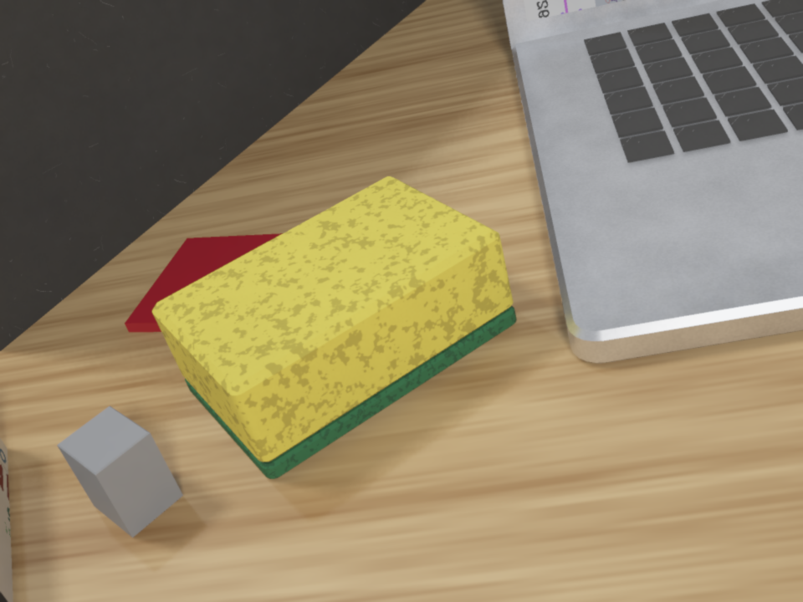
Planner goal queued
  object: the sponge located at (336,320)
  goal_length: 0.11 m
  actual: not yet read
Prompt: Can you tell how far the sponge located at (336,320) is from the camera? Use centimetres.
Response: 26.7 cm or so.

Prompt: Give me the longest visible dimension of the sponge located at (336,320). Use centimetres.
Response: Probably 9.9 cm.

